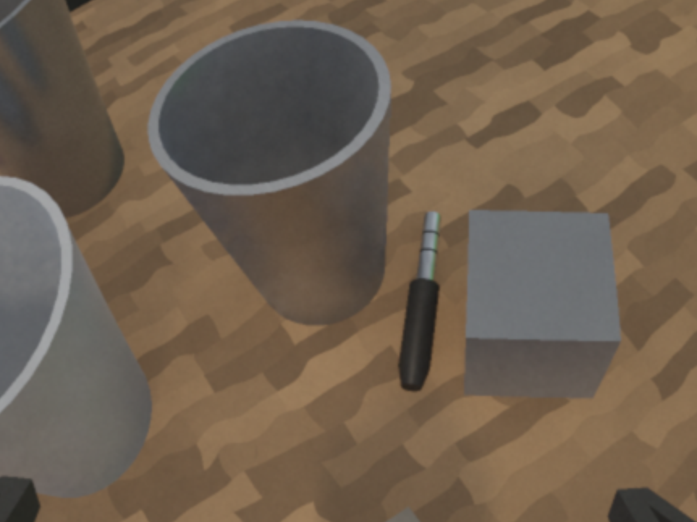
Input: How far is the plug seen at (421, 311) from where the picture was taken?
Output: 0.218m
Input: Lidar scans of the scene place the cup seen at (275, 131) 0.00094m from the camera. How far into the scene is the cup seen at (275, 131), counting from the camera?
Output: That 0.00094m doesn't fit this picture. I'd estimate 0.219m.
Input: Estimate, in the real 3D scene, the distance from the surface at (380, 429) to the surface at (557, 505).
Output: 0.06m
